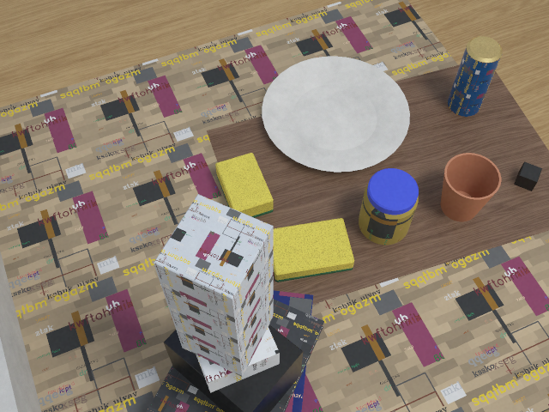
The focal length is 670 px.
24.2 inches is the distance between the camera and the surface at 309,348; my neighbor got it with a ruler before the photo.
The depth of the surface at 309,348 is 24.2 inches.
